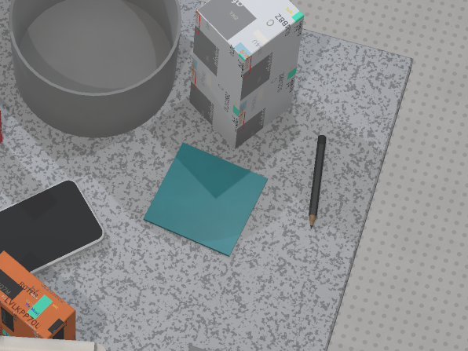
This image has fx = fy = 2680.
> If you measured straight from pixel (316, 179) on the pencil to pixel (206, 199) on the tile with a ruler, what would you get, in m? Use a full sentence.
The distance from pixel (316, 179) on the pencil to pixel (206, 199) on the tile is 0.11 metres.
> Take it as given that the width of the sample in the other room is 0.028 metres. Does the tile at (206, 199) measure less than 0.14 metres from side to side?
Yes
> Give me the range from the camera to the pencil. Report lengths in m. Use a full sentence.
The distance from the camera to the pencil is 2.66 metres.
